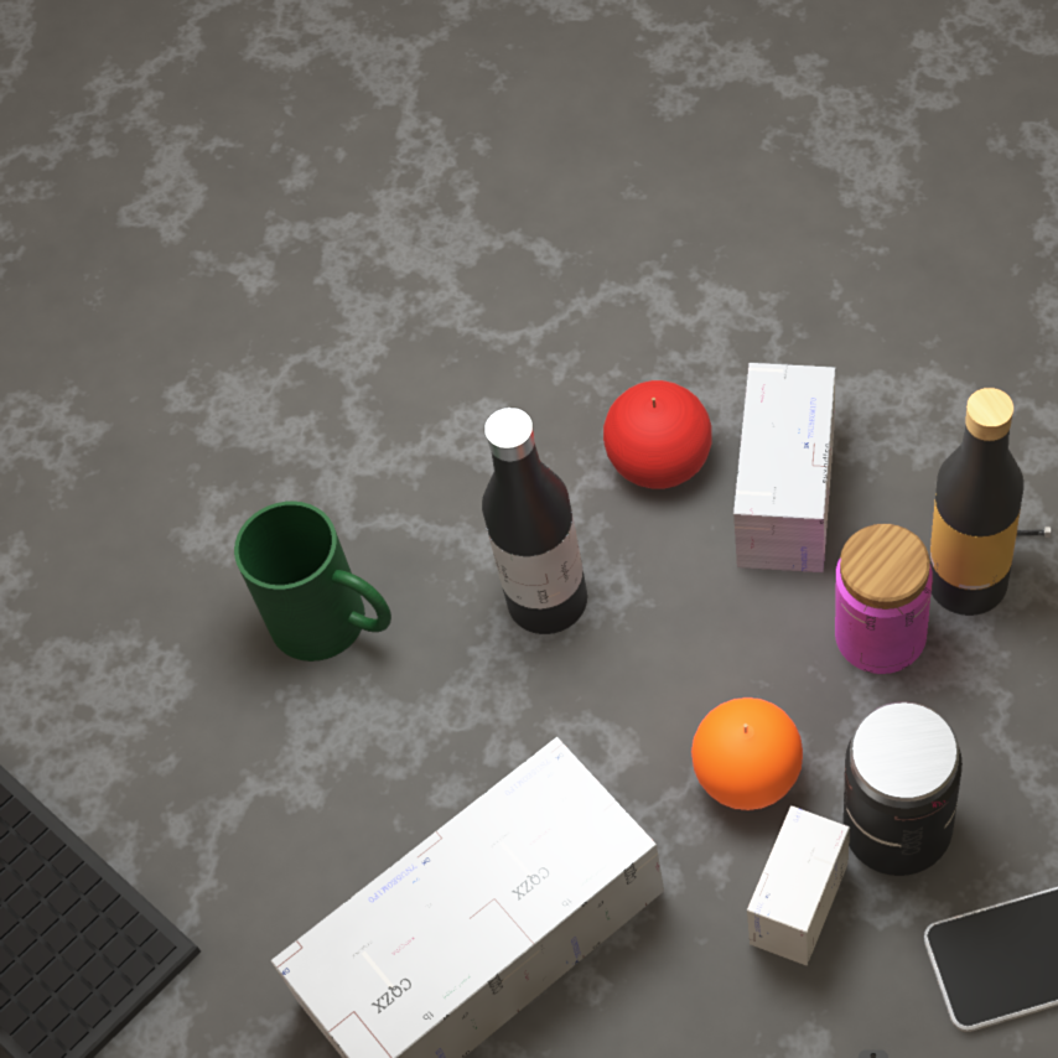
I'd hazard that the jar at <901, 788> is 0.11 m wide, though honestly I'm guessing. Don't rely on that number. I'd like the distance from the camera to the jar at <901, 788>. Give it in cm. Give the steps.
Physical span ~ 7.4 cm
Edges: (844, 785), (957, 791)
Apparent span = sqrt((957 - 844)**2 + (791 - 785)**2) = 113 px
Focal length ~ 2110 px
Depth = focal length * physical span / apparent span = 2110 * 7.4 / 113 = 138.2 cm
